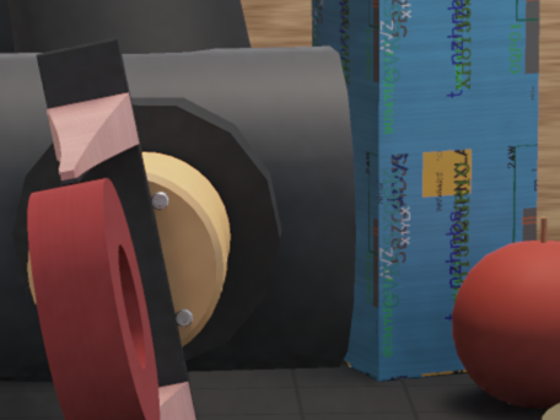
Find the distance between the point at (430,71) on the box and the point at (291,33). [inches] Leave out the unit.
17.6
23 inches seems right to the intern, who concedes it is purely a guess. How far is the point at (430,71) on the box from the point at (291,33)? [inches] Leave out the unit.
17.6
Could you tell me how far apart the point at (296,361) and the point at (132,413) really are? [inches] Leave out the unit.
9.6
